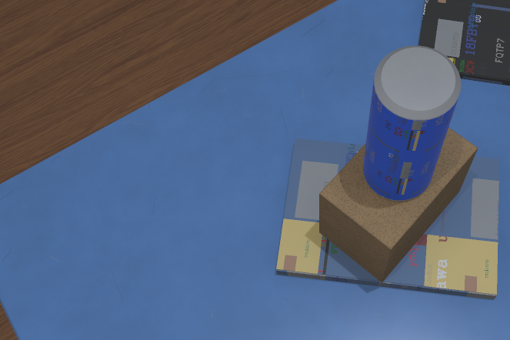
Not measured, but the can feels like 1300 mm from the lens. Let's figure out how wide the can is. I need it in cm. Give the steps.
Distance ≈ 47.8 cm
Opposite edges: (370, 110), (445, 135)
Span in the image = √((445 − 370)² + (135 − 110)²) = 79 px
Focal length ≈ 750 px
Physical span = distance × span in the image ÷ focal length = 47.8 × 79 ÷ 750 = 5.0 cm
